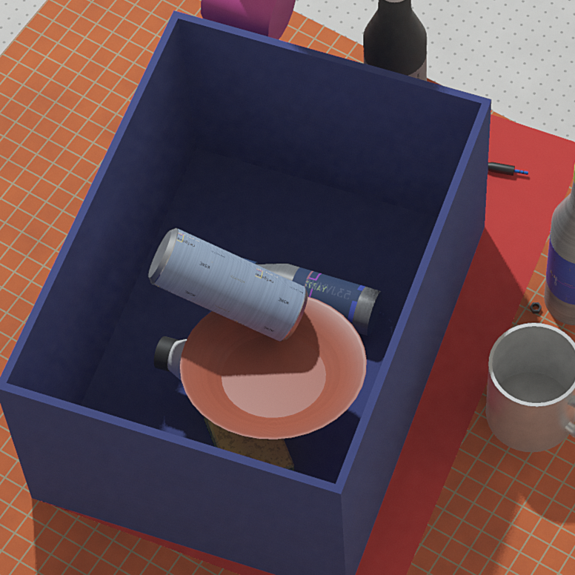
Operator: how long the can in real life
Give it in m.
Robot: 0.14 m
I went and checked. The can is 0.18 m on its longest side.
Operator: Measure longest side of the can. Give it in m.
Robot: 0.18 m
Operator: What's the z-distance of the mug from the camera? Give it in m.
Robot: 2.89 m
